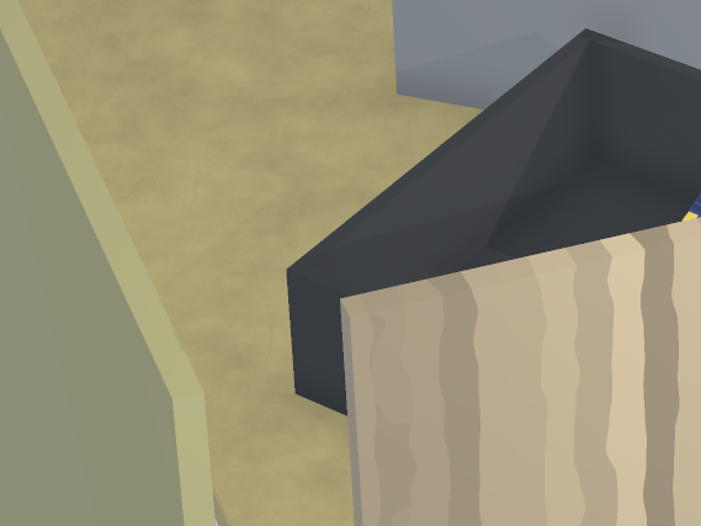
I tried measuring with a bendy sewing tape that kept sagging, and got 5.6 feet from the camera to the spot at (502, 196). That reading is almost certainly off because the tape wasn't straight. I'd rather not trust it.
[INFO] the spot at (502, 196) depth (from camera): 11.5 feet.
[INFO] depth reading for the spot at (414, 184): 11.1 feet.
